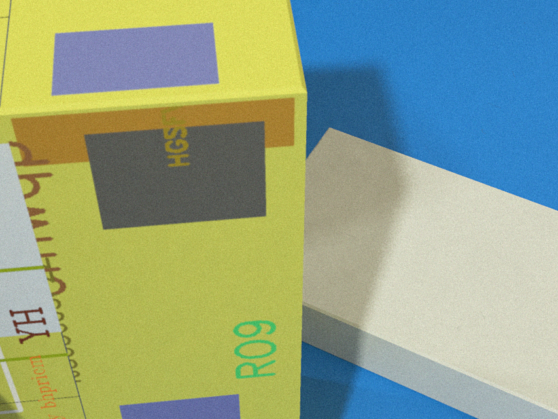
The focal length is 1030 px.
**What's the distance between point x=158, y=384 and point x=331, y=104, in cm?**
About 24.2 cm.

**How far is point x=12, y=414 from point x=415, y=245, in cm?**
About 17.6 cm.

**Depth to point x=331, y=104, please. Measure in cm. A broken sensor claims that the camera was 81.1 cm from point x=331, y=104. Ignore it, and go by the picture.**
About 45.2 cm.

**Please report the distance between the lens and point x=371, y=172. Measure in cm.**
About 39.2 cm.

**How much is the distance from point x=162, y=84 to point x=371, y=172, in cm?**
About 22.9 cm.

